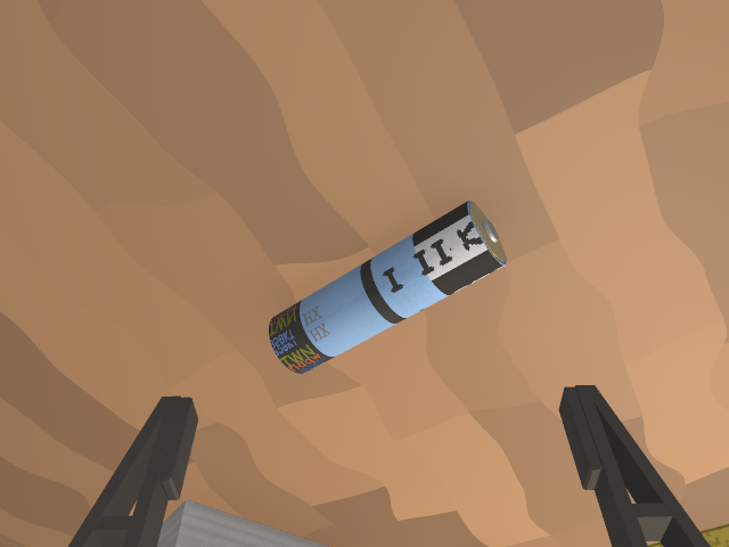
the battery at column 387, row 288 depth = 6.3 inches
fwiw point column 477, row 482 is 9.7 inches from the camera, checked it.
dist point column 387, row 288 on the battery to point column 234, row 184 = 1.8 inches
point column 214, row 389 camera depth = 8.2 inches
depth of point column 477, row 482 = 9.7 inches
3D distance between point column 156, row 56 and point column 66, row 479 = 6.9 inches
